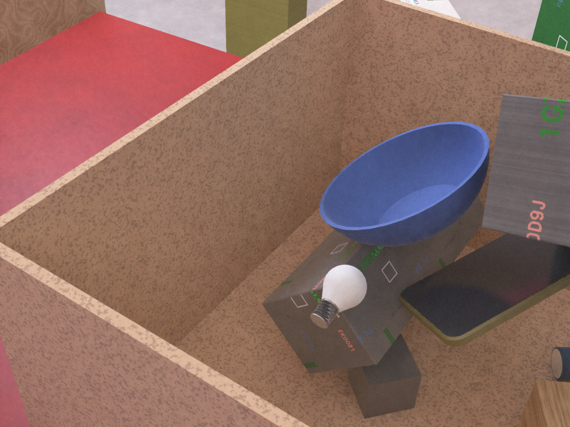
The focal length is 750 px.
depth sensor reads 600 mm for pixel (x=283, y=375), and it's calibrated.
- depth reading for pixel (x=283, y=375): 600 mm
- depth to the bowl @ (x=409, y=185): 576 mm
